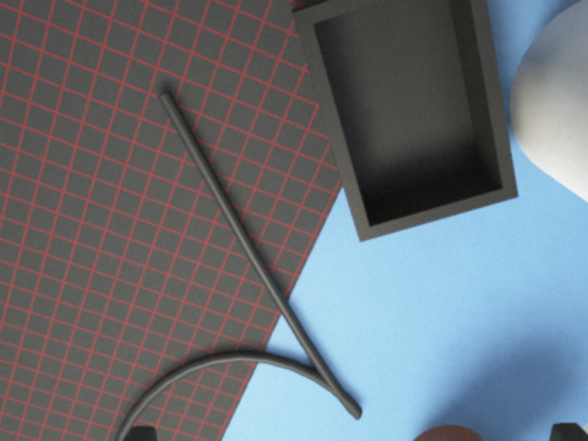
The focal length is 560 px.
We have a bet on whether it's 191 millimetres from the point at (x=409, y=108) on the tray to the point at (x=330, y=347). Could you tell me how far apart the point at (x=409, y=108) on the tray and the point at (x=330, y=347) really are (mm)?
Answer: 138 millimetres
